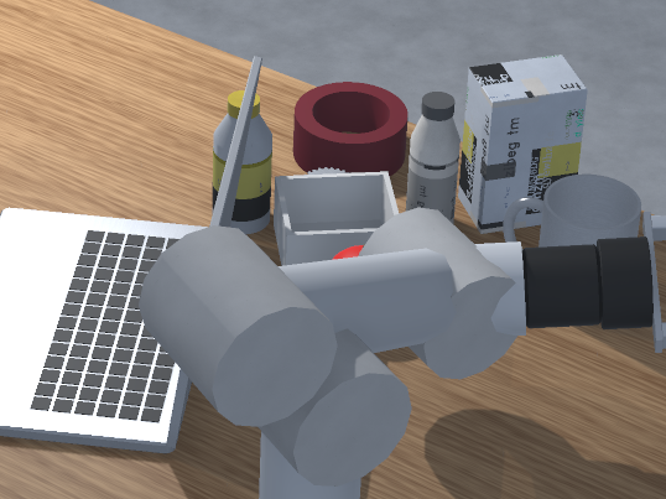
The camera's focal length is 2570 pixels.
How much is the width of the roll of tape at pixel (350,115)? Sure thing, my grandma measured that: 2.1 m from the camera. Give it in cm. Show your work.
Distance from the camera = 210.0 cm (given)
Endpoints: (293, 125), (406, 130)
Size in pixels = √((406 - 293)² + (130 - 125)²) = 113 px
Real size = distance from the camera × size in pixels / focal length = 210.0 × 113 / 2570 = 9.2 cm
